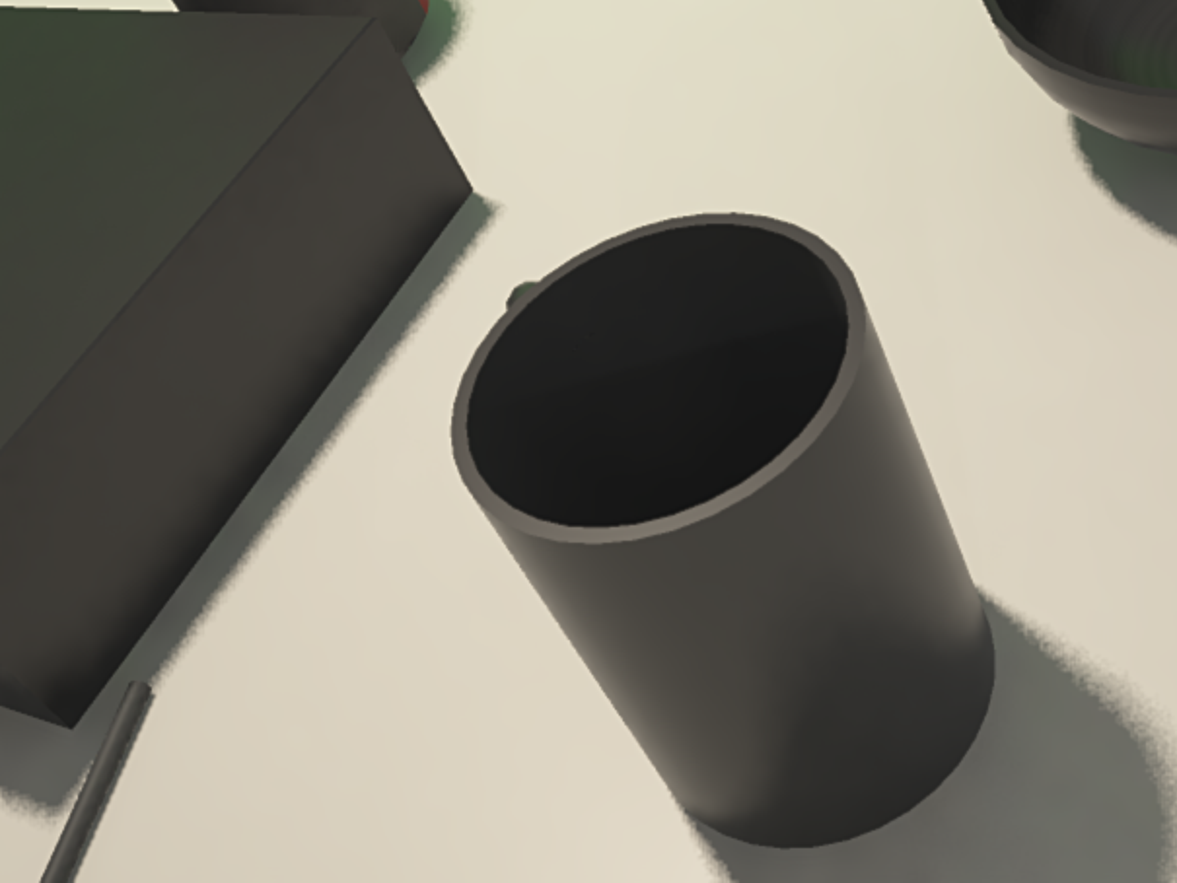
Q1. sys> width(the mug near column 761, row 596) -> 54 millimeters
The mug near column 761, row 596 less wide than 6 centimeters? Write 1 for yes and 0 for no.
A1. 1

